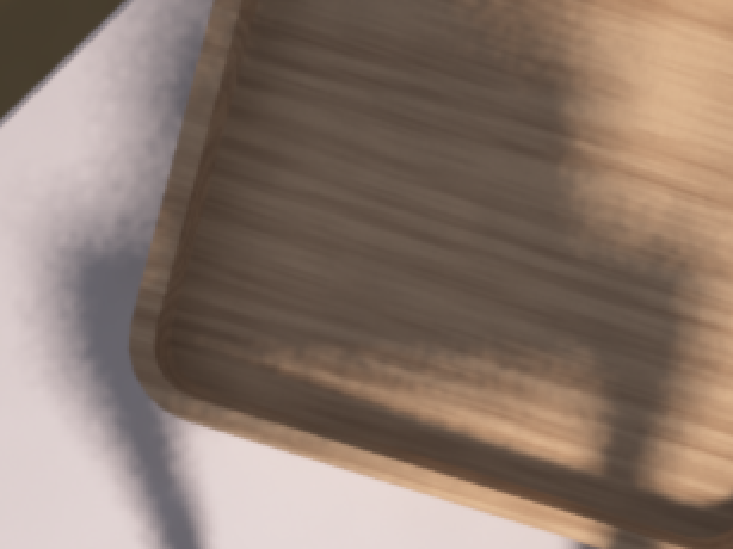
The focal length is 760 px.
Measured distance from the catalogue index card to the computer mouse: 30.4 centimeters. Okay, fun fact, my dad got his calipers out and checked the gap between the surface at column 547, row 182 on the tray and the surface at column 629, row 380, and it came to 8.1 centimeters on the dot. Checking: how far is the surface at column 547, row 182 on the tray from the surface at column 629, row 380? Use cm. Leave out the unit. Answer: 8.1
